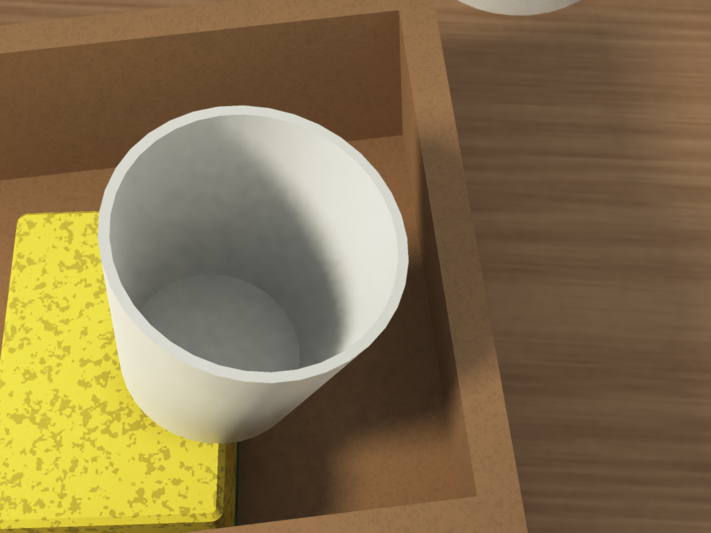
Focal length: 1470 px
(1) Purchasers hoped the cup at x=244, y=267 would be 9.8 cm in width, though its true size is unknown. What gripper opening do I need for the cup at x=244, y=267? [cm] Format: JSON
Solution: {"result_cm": 9.1}
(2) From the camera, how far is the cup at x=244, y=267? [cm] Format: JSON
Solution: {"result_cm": 47.4}
